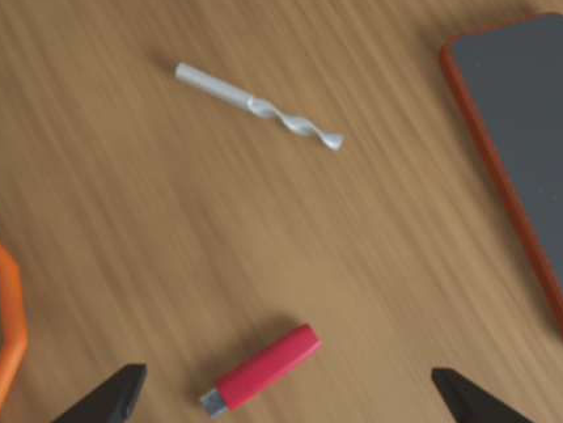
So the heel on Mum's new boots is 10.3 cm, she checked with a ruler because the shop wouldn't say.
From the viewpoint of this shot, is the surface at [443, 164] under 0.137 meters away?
no

